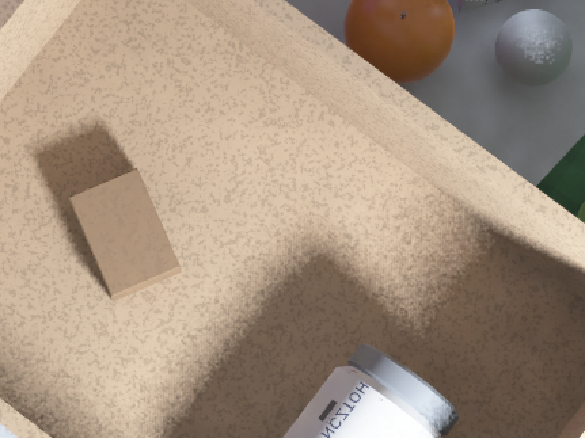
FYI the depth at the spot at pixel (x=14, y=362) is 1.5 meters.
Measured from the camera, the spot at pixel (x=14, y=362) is 1.5 meters away.
